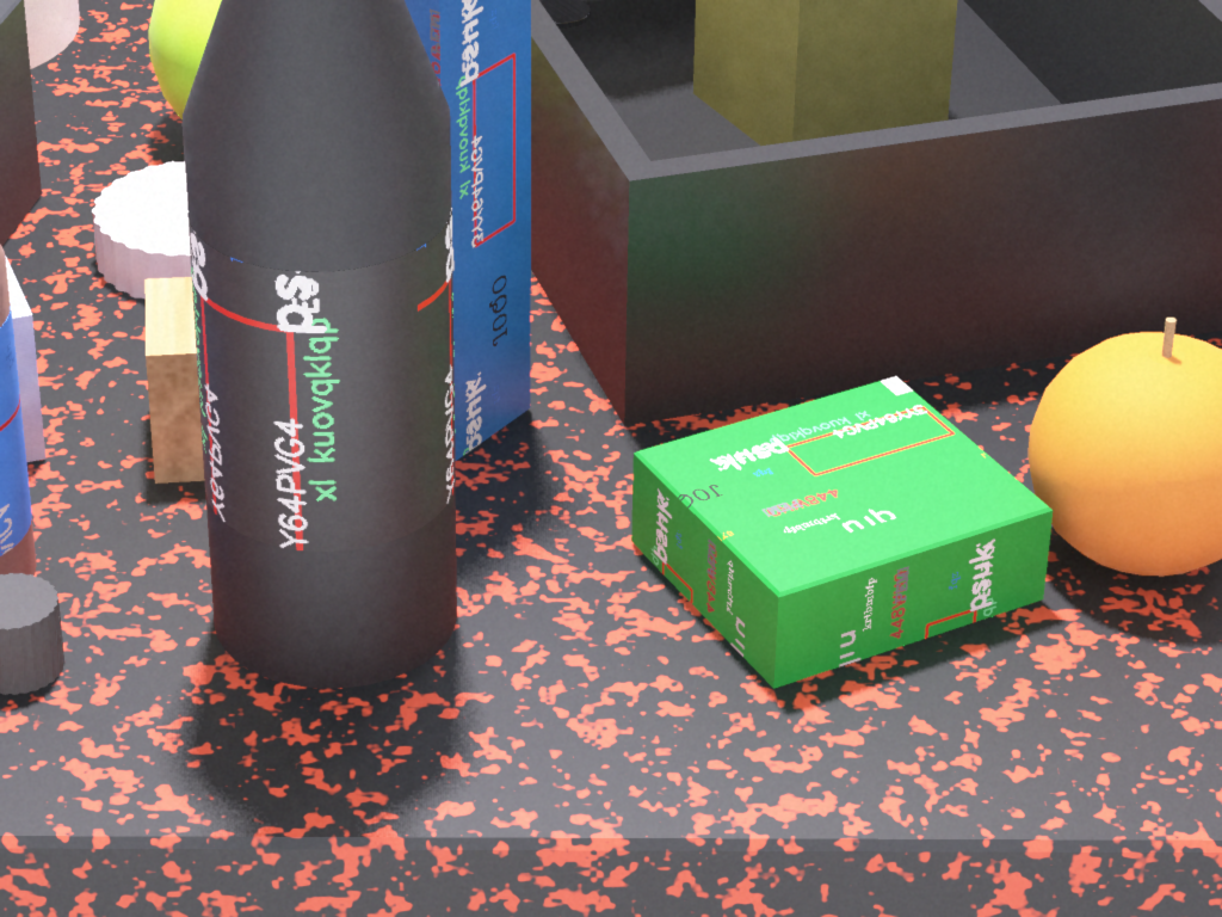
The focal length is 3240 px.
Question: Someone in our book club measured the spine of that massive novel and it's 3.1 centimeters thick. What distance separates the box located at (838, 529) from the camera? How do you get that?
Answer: Actual size ~ 8.8 cm
Edges: (671, 581), (1006, 470)
Size in pixels = sqrt((1006 - 671)**2 + (581 - 470)**2) = 353 px
Depth = focal length * actual size / size in pixels = 3240 * 8.8 / 353 = 80.8 cm
